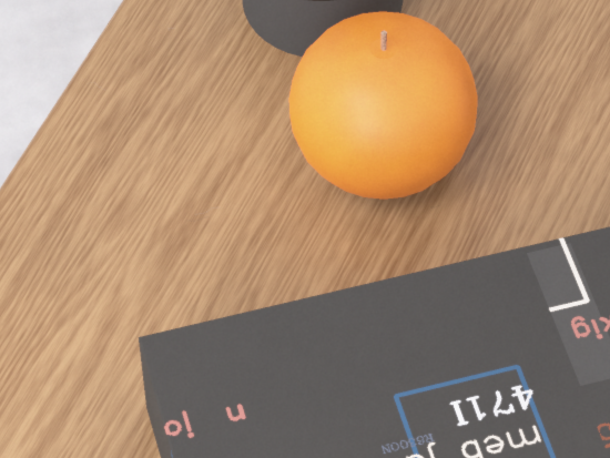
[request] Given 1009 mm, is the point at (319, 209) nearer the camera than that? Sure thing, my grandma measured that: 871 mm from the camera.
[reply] Yes.
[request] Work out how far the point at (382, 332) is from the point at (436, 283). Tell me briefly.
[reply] It comes to 24 mm.
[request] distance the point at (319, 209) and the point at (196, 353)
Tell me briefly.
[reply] I get 97 mm.
